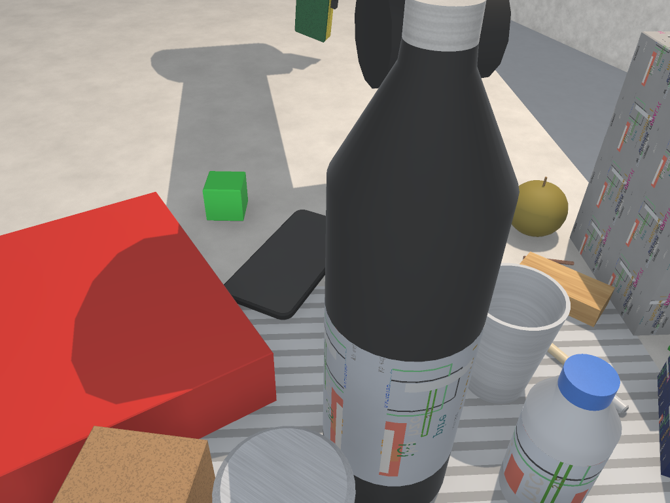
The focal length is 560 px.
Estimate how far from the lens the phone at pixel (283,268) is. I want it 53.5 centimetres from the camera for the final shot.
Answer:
Approx. 55.3 centimetres.
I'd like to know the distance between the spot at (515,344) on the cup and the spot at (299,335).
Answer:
Approx. 18.9 centimetres.
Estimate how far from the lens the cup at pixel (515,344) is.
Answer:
Approx. 38.8 centimetres.
